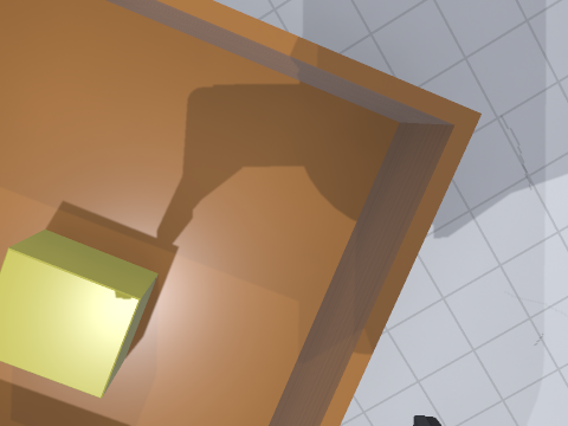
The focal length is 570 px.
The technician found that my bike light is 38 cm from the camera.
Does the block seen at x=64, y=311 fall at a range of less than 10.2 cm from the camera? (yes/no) No
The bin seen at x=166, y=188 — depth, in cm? 18.1 cm
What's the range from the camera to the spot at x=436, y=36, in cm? 17.8 cm
